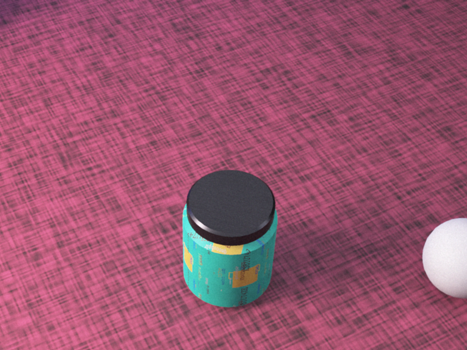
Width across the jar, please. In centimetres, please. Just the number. 7.3
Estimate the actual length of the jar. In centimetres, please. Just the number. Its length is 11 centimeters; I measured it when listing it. 11
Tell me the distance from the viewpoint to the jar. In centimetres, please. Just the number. 59.5
